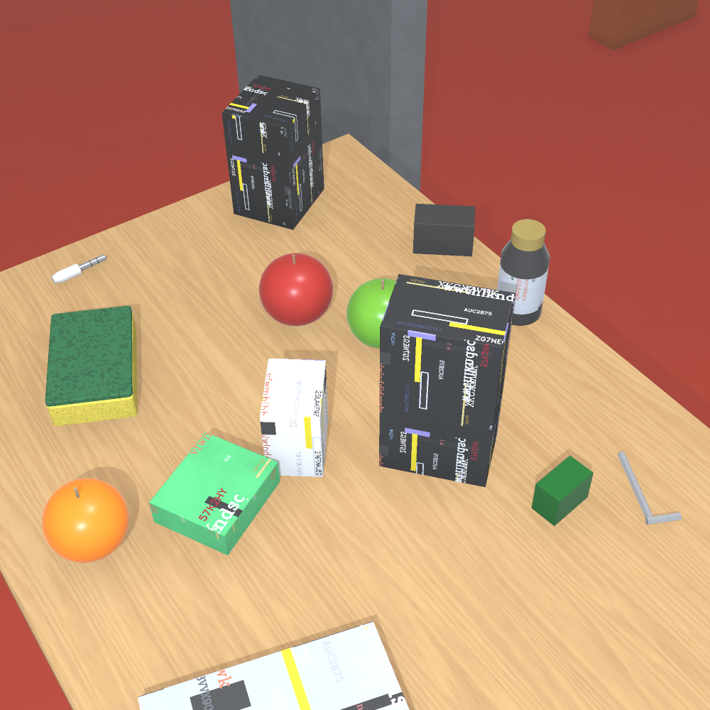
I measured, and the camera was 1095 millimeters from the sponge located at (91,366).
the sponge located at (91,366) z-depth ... 1095 millimeters
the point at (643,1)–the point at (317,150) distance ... 2771 millimeters
